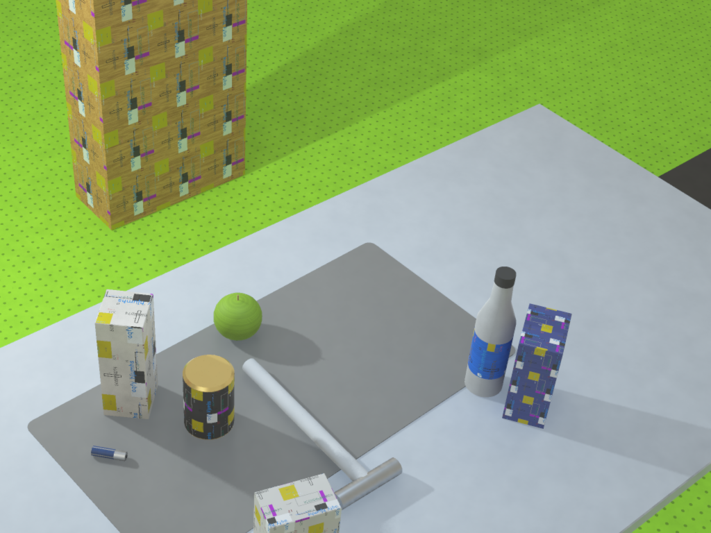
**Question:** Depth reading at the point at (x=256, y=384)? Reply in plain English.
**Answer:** Its depth is about 1.81 m.

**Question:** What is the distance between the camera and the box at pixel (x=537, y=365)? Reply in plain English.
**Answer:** About 1.72 m from the camera.

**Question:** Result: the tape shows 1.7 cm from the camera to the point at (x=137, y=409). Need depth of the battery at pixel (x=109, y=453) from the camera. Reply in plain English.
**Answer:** 1.68 m from the camera.

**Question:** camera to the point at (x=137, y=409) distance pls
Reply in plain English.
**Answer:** About 1.74 m, going by the photo. Is 1.7 cm a typo?

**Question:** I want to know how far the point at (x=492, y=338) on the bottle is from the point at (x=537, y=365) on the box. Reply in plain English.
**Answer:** They're about 0.08 m apart.

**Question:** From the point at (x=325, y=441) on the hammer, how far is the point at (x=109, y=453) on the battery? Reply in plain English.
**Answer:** Close to 0.31 m.

